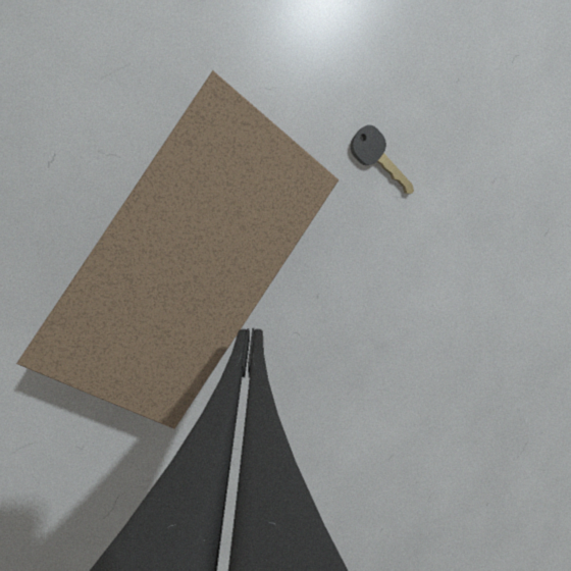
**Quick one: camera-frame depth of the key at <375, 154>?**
17.7 centimeters or so.

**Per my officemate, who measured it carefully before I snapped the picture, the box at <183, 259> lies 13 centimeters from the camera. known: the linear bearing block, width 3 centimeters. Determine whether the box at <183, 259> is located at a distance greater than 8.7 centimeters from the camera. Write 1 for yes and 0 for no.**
1

